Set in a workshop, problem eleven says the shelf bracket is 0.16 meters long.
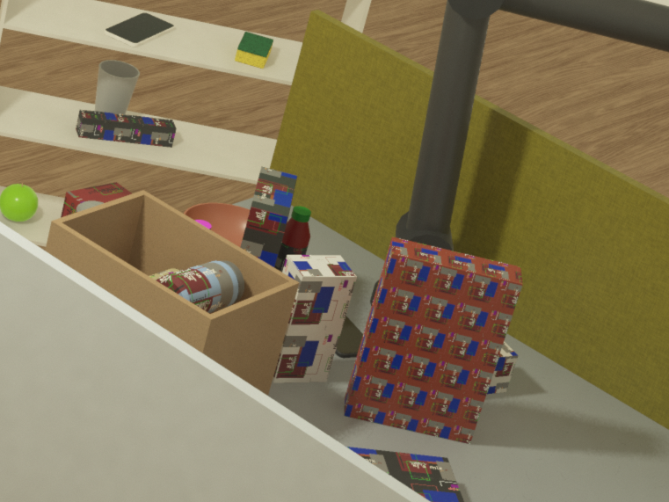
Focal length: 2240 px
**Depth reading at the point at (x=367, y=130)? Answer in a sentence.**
The camera is 3.77 meters from the point at (x=367, y=130).

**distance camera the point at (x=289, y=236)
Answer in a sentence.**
That's 3.58 meters.

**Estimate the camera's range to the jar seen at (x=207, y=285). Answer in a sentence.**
The camera is 3.14 meters from the jar seen at (x=207, y=285).

